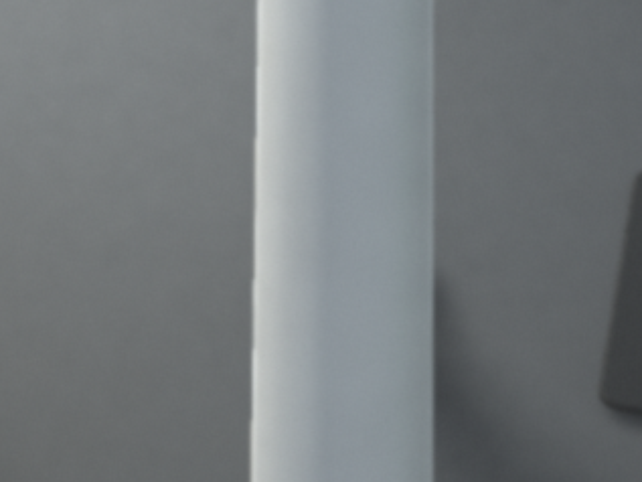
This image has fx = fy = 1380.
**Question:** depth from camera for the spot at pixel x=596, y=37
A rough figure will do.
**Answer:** 33 in.

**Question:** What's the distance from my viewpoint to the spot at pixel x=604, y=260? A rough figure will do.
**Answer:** 30 in.

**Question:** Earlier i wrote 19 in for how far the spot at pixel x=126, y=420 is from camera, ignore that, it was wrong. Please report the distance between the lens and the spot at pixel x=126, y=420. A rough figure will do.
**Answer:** 29 in.

